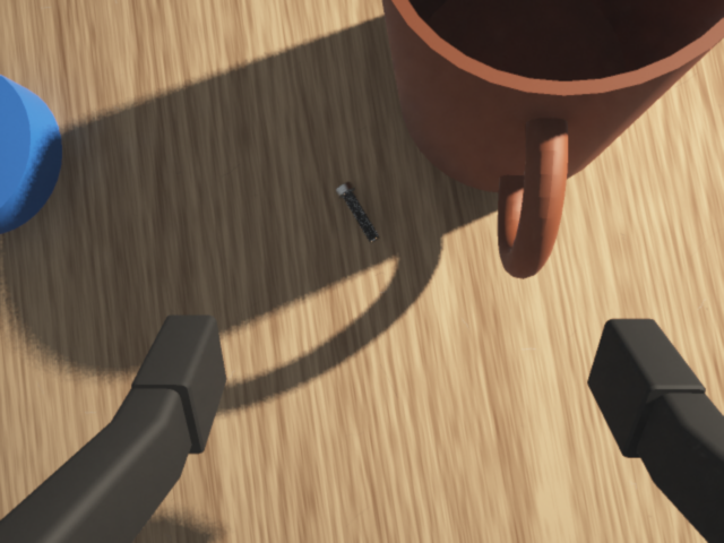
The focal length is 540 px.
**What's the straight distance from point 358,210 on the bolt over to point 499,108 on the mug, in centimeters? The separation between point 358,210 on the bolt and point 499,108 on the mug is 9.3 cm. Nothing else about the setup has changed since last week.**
It comes to 9.3 cm.

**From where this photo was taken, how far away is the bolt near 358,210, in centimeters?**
That's 21.4 cm.

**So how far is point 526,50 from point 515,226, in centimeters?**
I get 7.9 cm.

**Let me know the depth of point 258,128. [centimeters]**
22.8 cm.

